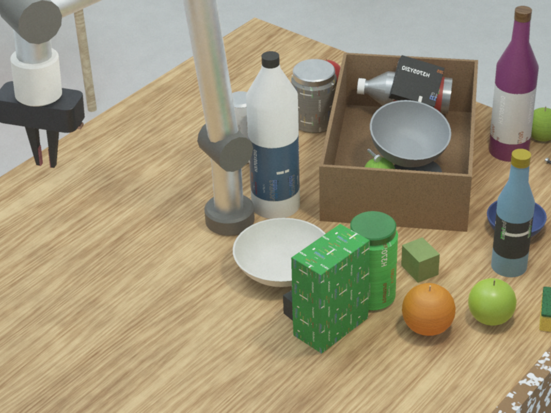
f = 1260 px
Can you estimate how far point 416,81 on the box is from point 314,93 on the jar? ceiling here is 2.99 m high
0.19 m
